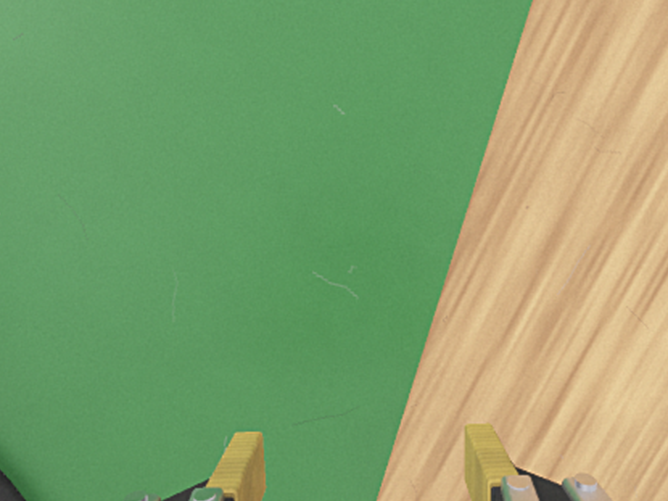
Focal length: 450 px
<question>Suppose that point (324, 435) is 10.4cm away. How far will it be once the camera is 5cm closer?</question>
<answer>5.4cm</answer>
